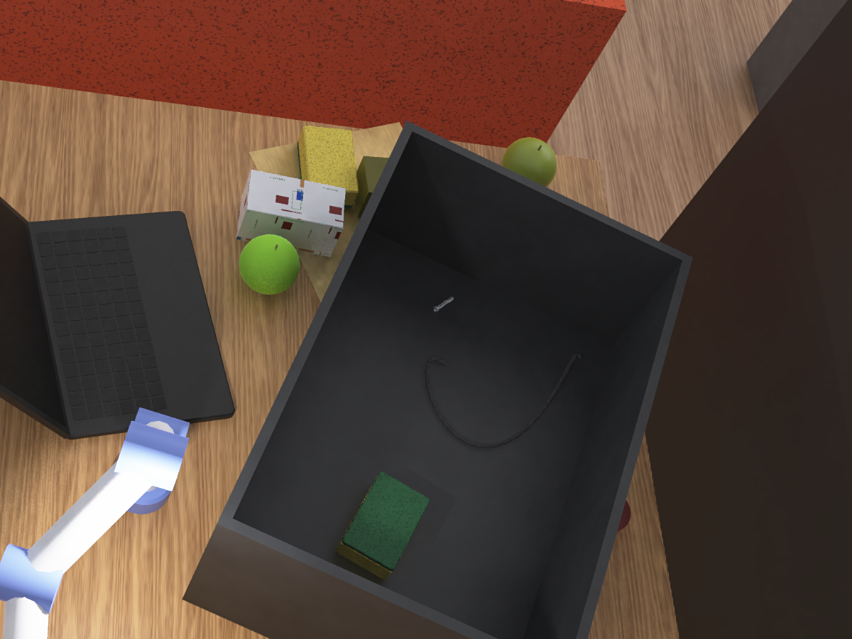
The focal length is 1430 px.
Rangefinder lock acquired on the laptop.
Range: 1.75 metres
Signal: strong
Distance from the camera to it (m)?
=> 1.75 metres.
